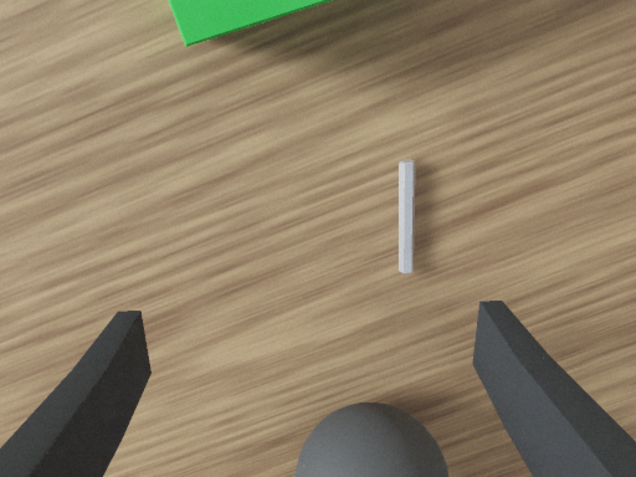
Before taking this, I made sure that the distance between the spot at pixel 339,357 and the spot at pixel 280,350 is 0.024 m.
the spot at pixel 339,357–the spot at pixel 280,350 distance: 0.024 m.
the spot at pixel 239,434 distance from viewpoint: 0.218 m.
